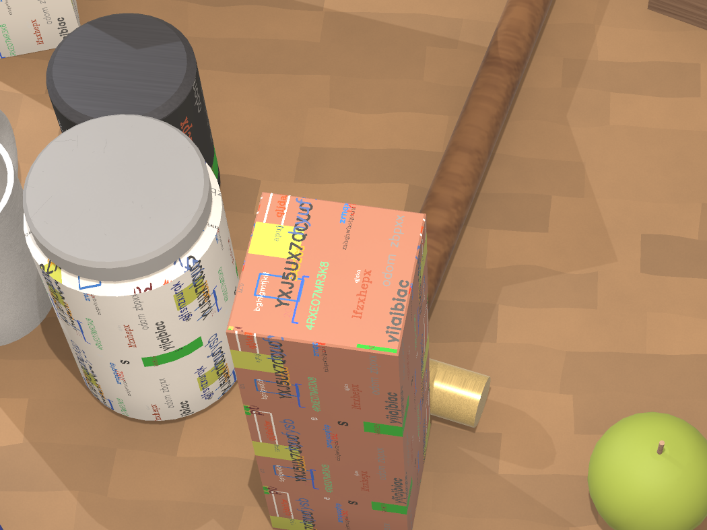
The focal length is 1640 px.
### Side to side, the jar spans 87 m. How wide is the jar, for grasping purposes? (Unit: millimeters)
It looks closer to 87 millimeters, so I'd double-check that 87 m.

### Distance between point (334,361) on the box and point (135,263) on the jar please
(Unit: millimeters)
120 millimeters

